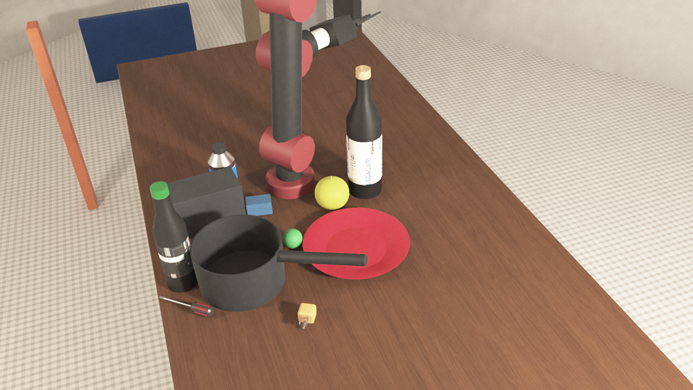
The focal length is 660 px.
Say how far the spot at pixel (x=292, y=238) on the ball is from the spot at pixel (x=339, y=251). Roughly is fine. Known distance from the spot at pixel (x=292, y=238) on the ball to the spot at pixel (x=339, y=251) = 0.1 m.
0.1 m
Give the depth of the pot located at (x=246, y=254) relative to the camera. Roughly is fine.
about 1.3 m
